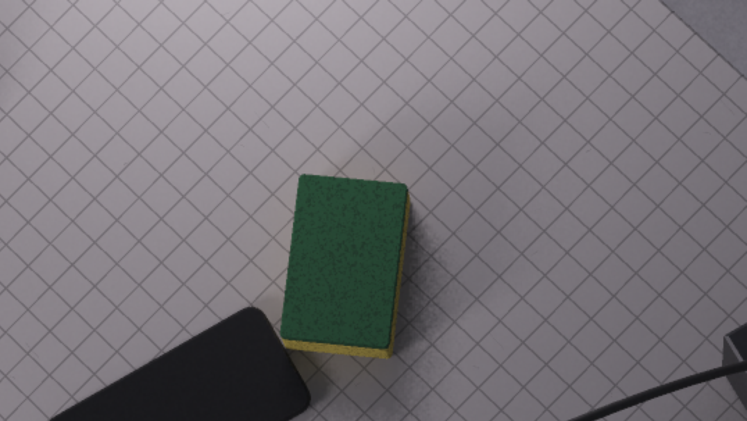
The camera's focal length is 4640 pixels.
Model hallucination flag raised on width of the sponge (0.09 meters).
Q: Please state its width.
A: 0.07 meters.
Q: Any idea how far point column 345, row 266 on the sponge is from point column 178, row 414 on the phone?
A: 0.14 meters.
